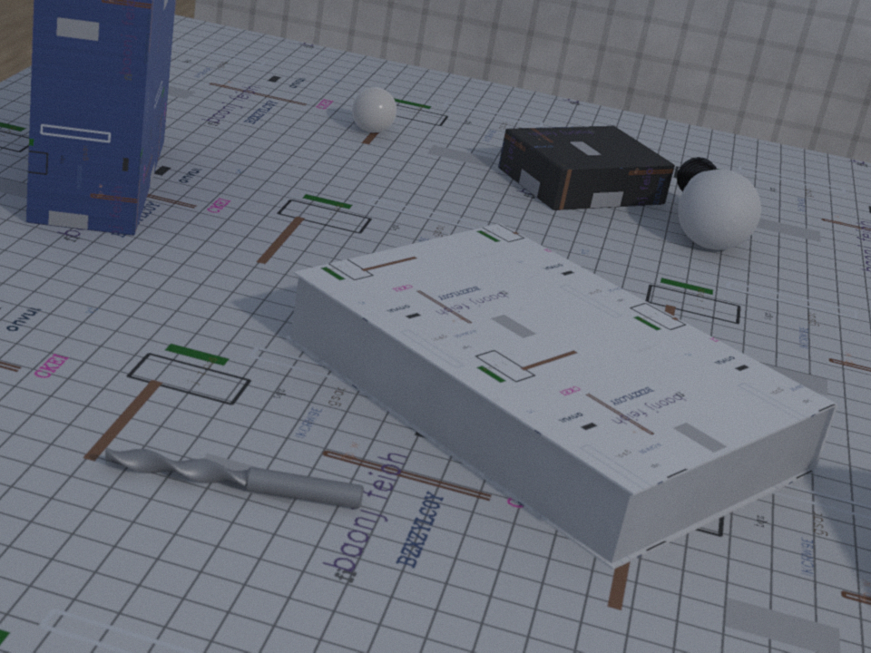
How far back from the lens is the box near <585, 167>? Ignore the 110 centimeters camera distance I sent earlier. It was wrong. About 86.7 centimeters
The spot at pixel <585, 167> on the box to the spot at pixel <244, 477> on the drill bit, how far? About 39.4 centimeters
